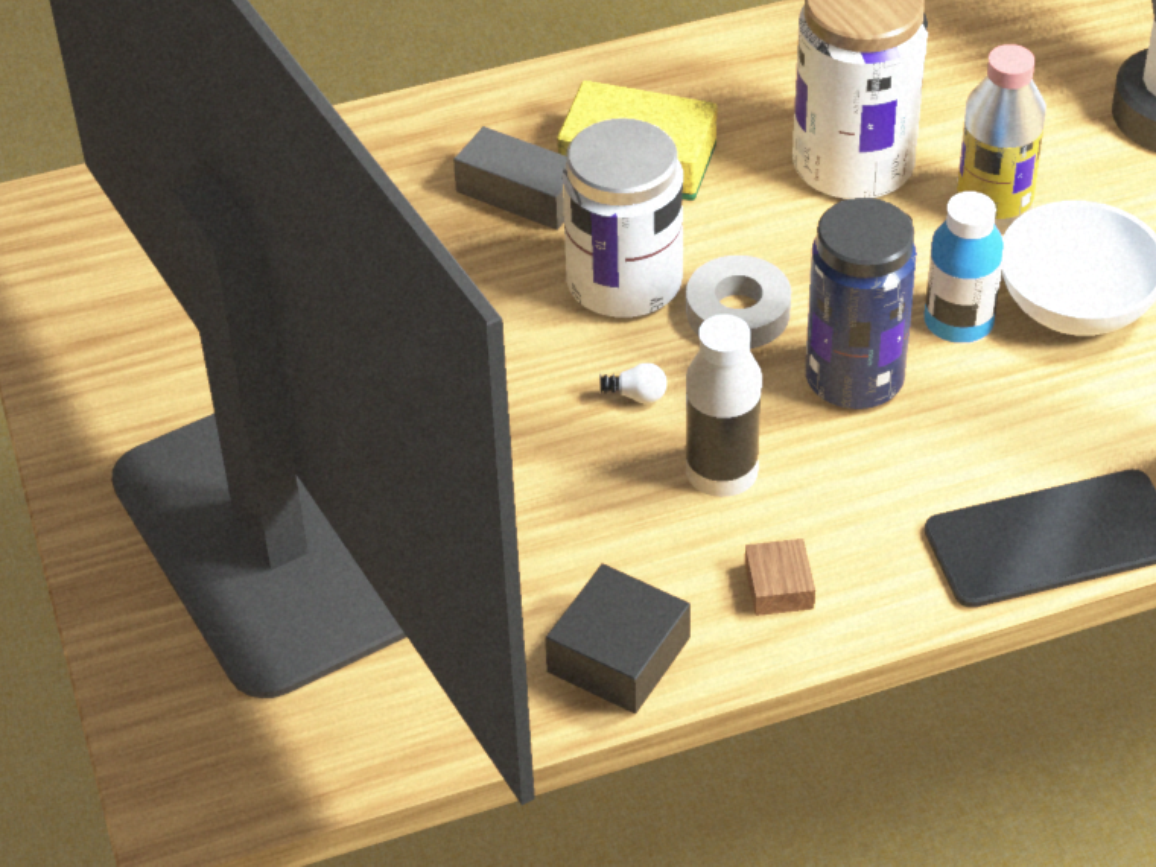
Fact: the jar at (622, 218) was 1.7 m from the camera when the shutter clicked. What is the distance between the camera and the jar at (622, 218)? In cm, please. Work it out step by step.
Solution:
Distance from the camera: about 170.0 cm (given)
So the depth is 170.0 cm.
